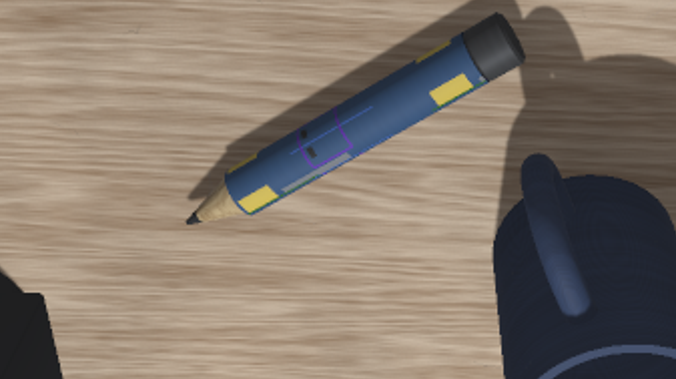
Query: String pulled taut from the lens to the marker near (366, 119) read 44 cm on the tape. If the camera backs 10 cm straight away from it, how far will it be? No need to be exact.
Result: Going by the figure you gave, it's 54 cm.
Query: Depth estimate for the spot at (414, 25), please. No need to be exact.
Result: The distance from the camera to the spot at (414, 25) is 44 cm.
